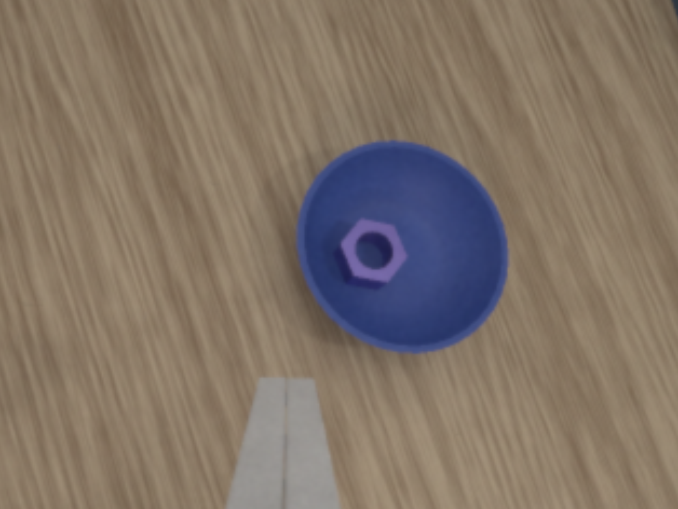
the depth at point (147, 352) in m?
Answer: 0.254 metres.
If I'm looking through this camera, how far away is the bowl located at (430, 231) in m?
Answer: 0.299 metres.
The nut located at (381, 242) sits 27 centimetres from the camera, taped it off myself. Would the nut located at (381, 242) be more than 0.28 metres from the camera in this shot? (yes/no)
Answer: No.
